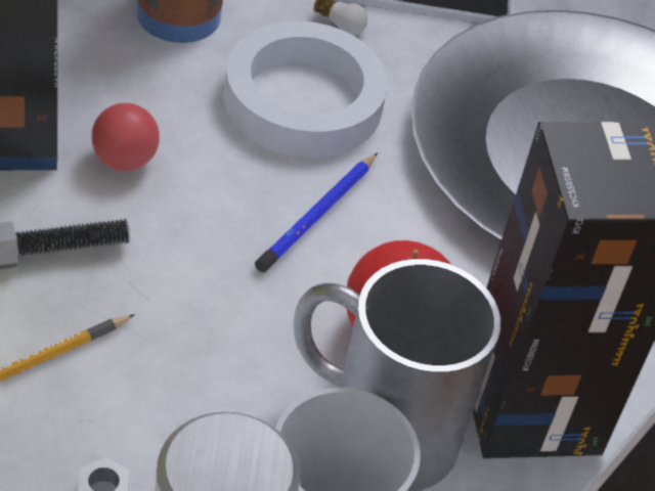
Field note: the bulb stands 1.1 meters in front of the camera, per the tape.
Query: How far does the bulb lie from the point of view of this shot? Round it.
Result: 1.1 meters
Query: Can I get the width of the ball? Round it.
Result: 0.04 meters
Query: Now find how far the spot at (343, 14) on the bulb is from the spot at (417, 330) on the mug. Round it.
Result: 0.31 meters
